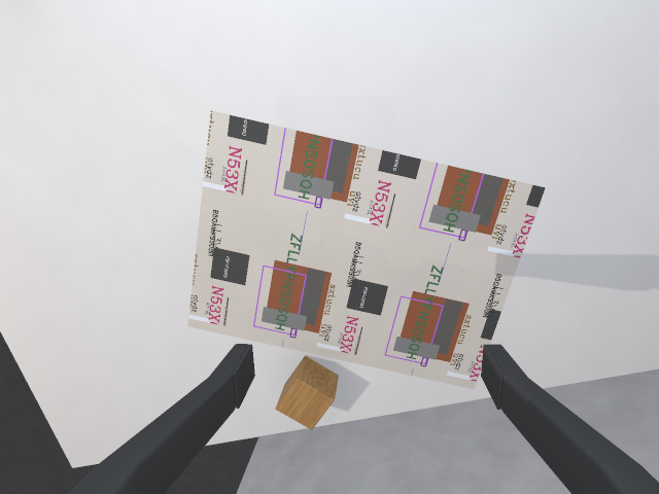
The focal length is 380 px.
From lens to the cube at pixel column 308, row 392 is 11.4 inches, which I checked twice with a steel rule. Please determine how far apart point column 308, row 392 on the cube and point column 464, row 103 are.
about 9.4 inches
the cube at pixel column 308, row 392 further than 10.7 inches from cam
yes
